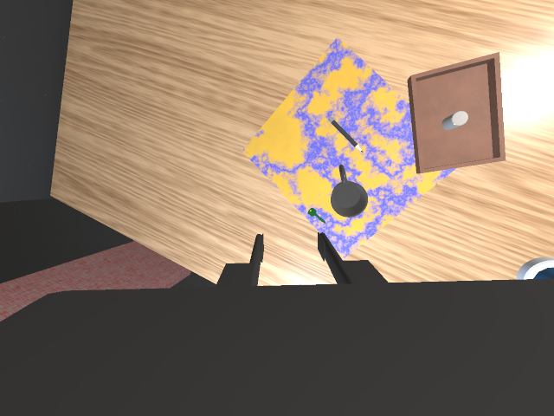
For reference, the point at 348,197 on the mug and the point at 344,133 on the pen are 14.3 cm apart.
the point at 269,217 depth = 57.6 cm
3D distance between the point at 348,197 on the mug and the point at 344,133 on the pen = 14.3 cm
